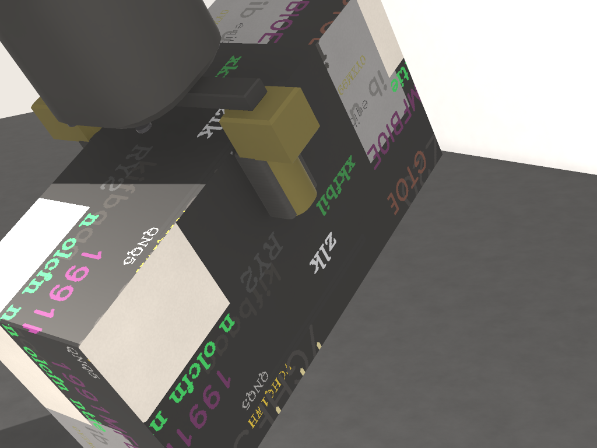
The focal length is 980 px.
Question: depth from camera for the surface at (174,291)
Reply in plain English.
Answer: The z-distance from the camera to the surface at (174,291) is 29.6cm.

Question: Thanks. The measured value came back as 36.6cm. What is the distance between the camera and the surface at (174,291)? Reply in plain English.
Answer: The distance between the lens and the surface at (174,291) is 36.6cm.

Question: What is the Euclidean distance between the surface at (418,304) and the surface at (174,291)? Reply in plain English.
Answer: The surface at (418,304) and the surface at (174,291) are 261.8cm apart.

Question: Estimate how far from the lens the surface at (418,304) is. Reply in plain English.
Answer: Measured from the camera, the surface at (418,304) is 294.3cm away.

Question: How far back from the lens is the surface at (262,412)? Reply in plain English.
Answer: The camera is separated from the surface at (262,412) by 41.6cm.

